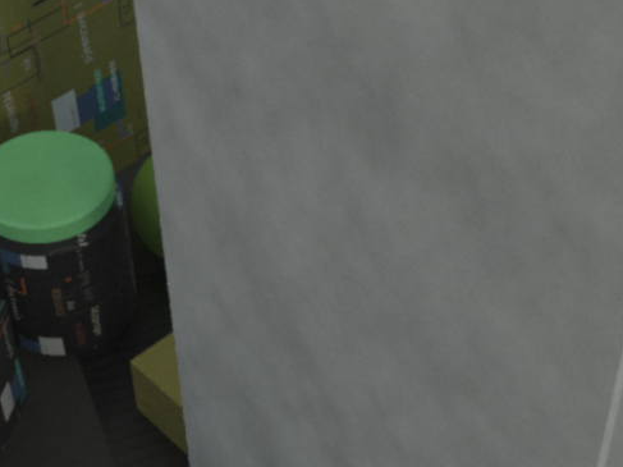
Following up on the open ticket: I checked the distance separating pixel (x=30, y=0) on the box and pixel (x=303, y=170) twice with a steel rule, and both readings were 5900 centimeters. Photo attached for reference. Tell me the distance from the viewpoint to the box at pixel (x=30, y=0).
Somewhere near 89.9 centimeters.
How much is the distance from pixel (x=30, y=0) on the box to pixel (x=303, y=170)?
5900 centimeters can't be right. It looks like about 43.1 centimeters.
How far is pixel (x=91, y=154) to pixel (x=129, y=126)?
Straight line: 13.9 centimeters.
